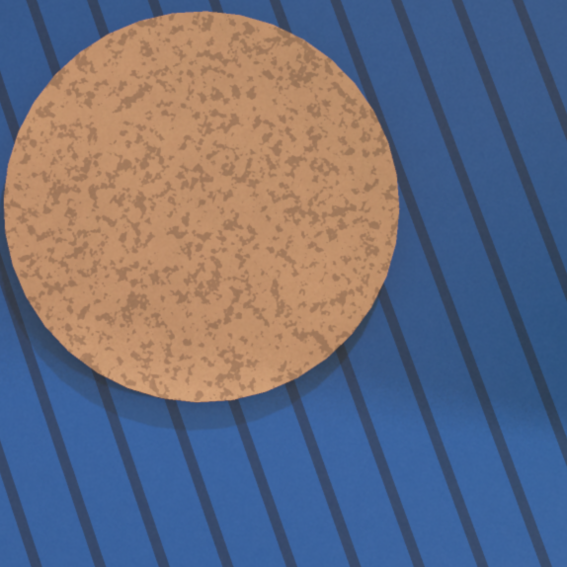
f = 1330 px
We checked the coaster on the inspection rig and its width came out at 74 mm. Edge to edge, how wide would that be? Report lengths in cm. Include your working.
Physical span ≈ 7.4 cm, as given
Answer: 7.4 cm
